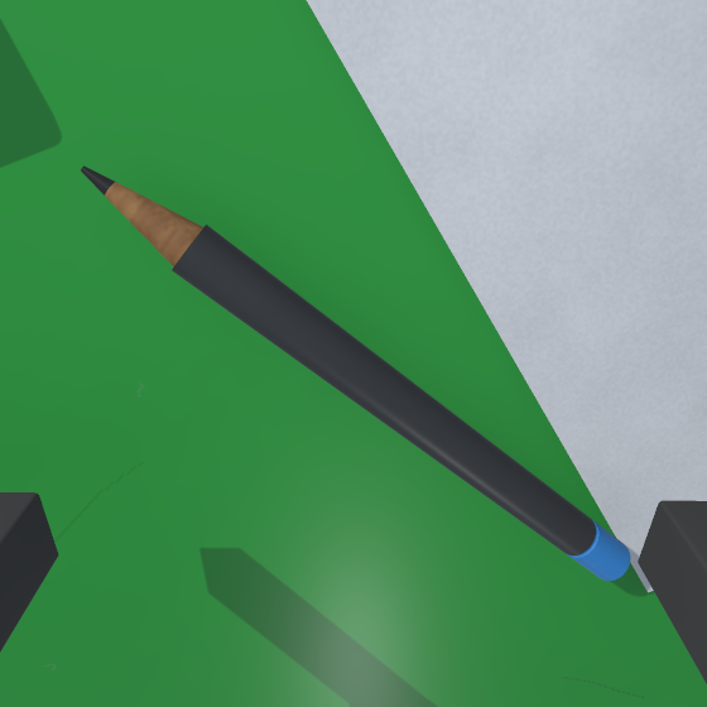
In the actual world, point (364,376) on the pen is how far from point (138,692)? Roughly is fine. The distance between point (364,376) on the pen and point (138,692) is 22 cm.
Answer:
It comes to 22 cm.
